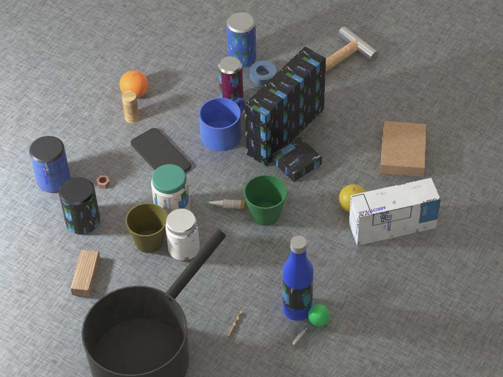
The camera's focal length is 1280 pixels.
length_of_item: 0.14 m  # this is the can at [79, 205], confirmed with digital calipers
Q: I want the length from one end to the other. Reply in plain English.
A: 0.14 m.
